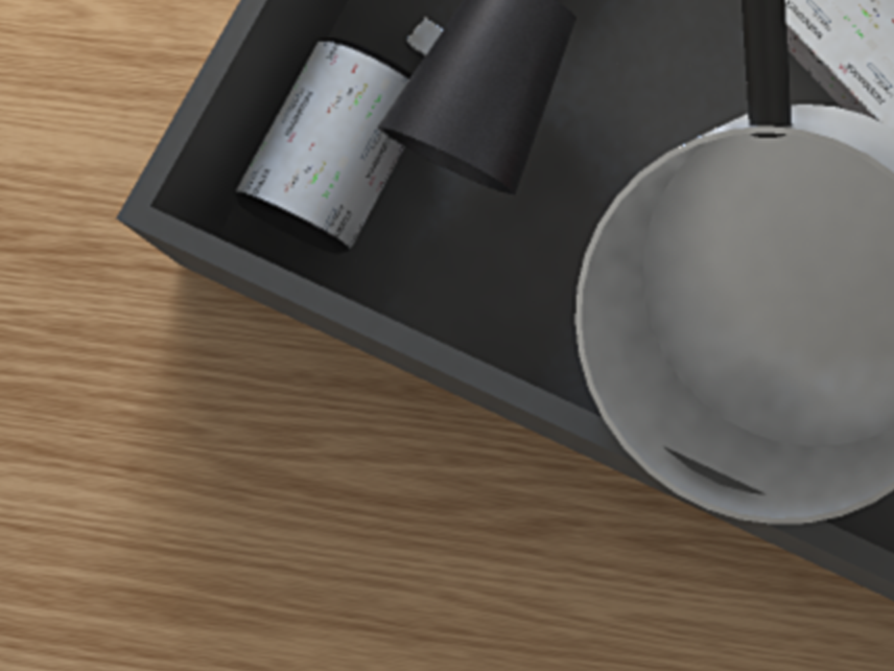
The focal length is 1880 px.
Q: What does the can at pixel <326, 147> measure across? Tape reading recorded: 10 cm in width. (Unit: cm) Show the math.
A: Real size = 10.0 cm, as given
There's nothing to calculate: the width is 10.0 cm.
